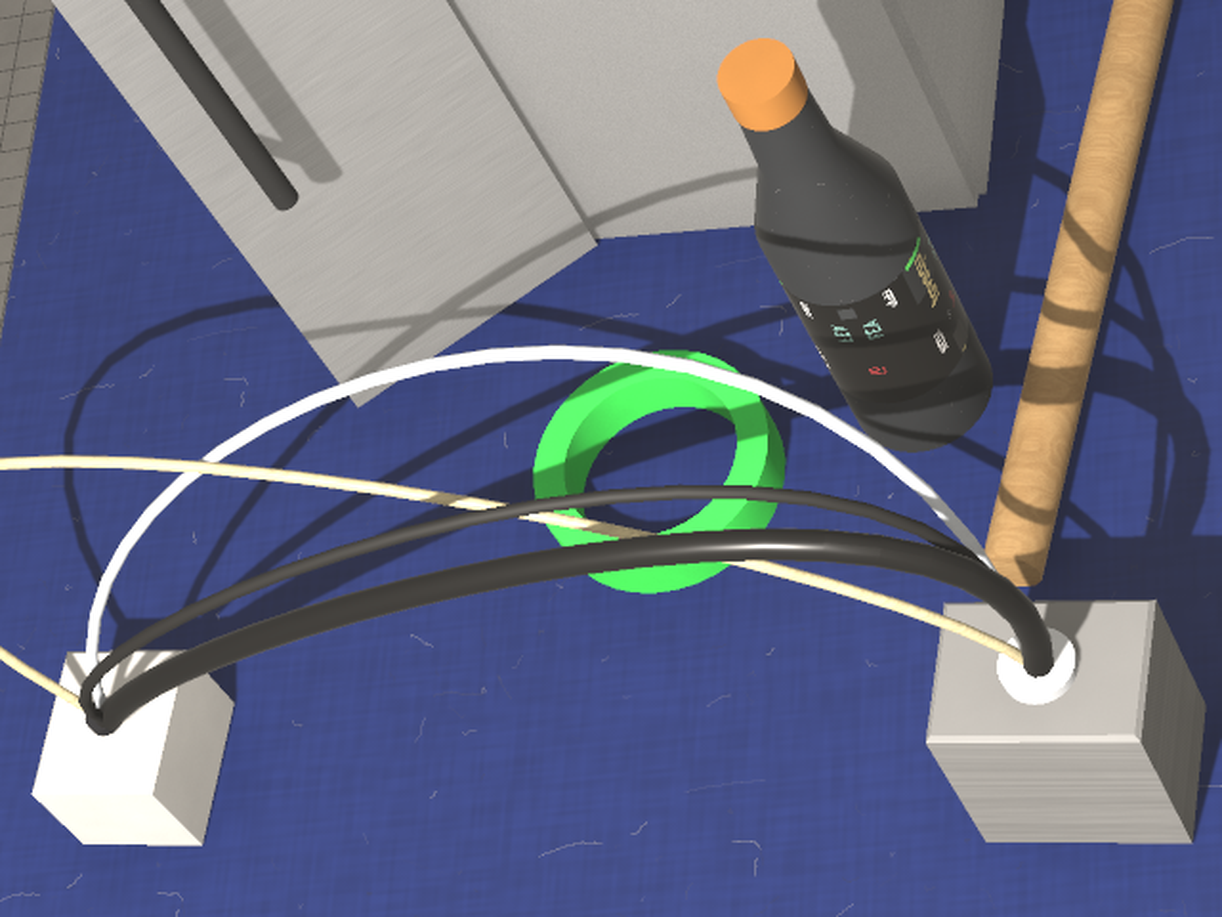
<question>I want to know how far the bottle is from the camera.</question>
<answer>5.1 ft.</answer>
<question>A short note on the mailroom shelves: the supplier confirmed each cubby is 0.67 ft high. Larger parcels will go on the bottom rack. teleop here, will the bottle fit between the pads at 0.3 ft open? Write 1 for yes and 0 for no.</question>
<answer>1</answer>
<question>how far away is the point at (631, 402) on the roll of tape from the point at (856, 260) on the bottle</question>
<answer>0.6 ft.</answer>
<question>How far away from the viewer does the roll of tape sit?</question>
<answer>5.6 ft.</answer>
